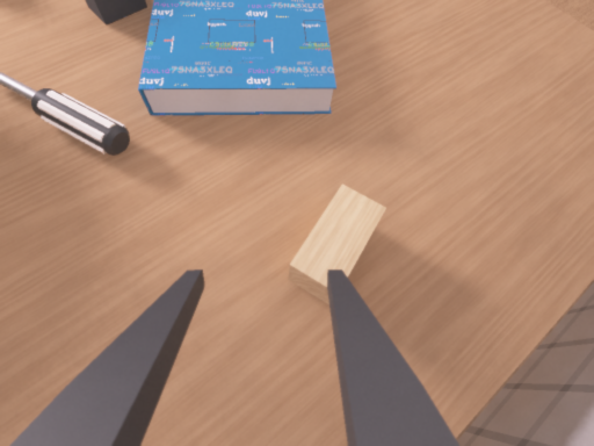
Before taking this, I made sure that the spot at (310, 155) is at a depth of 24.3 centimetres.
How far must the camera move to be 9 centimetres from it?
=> 15.3 centimetres
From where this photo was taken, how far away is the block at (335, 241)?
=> 18.4 centimetres
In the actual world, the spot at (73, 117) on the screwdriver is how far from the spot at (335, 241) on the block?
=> 18.8 centimetres
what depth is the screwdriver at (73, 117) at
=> 21.9 centimetres
